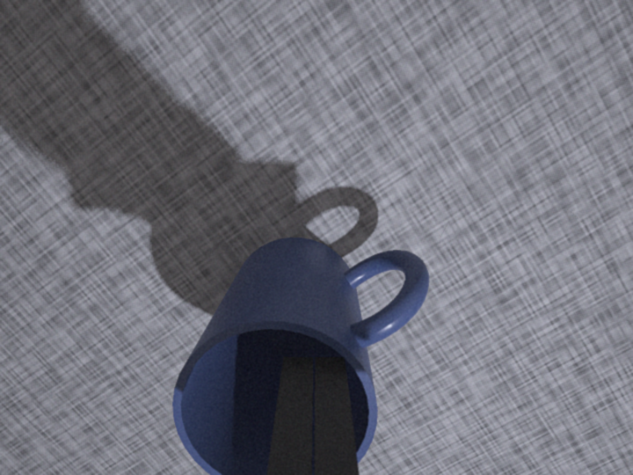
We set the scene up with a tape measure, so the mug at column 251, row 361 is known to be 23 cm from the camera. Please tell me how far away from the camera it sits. I'll go with the given 23 cm.
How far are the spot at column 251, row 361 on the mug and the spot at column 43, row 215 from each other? 14.5 cm
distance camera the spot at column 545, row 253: It's 24.2 cm away.
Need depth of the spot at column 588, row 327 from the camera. The camera is 25.4 cm from the spot at column 588, row 327.
